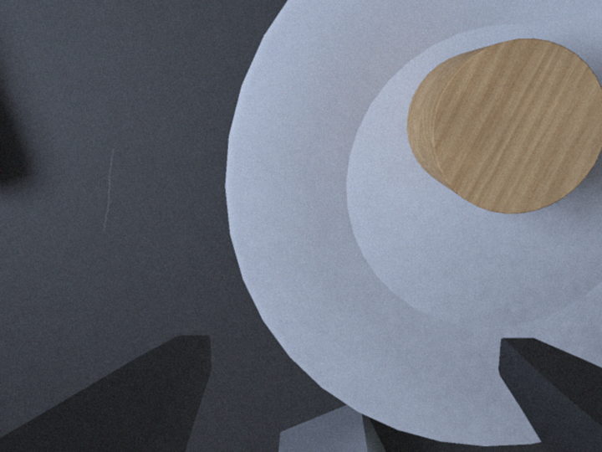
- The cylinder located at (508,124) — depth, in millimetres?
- I'd say 148 mm.
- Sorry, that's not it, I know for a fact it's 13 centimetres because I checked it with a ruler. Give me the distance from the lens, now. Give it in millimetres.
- That's given as 130 mm.
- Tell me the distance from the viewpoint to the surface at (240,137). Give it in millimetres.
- 157 mm.
